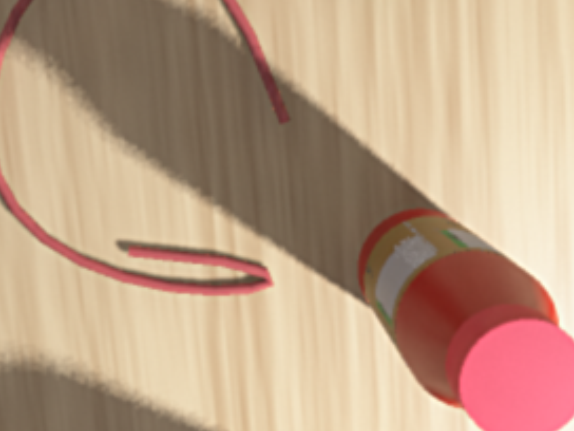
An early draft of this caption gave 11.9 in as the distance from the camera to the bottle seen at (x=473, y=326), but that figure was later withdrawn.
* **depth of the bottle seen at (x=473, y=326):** 8.7 in
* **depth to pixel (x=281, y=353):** 12.8 in
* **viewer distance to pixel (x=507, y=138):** 12.5 in
